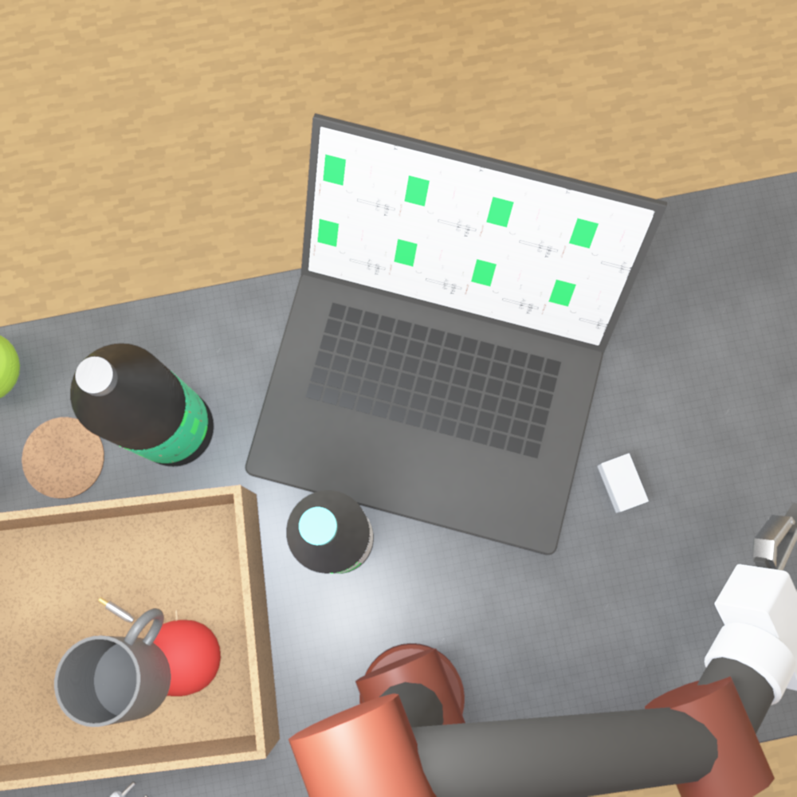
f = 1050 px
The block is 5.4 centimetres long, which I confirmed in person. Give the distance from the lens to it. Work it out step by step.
Actual size ~ 5.4 cm (given)
Edge pixels: (613, 459), (632, 506)
Size in pixels = sqrt((632 - 613)**2 + (506 - 459)**2) = 51 px
Depth = focal length * actual size / size in pixels = 1050 * 5.4 / 51 = 111.2 cm
